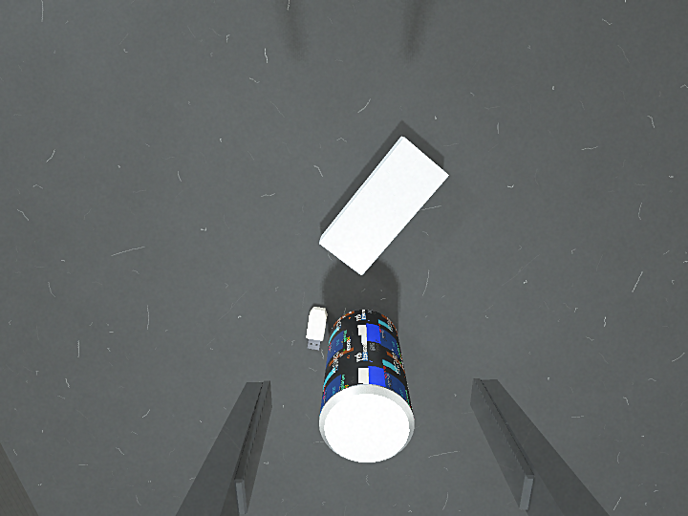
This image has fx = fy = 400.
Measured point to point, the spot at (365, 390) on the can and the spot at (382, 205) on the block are 14.2 centimetres apart.
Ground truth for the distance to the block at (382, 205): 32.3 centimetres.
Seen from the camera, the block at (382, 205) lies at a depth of 32.3 centimetres.
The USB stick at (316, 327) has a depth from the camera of 37.8 centimetres.
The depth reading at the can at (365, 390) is 26.6 centimetres.
